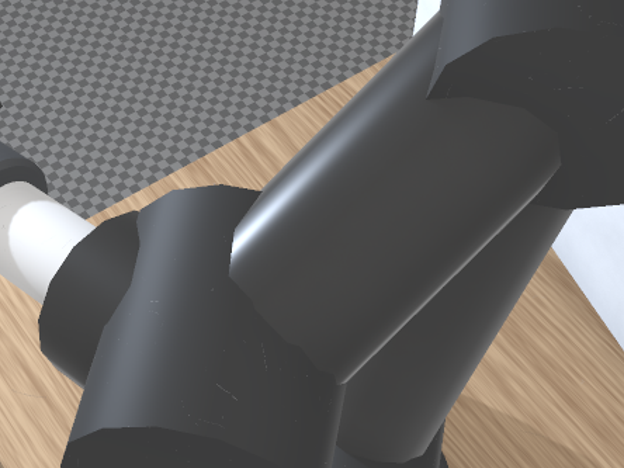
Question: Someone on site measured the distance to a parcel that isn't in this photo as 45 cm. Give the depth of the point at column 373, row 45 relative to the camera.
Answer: Looks like 251.9 cm.

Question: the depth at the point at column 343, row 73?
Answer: I'd estimate 247.7 cm.

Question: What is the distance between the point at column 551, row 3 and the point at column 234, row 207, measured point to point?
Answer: ~15.3 cm

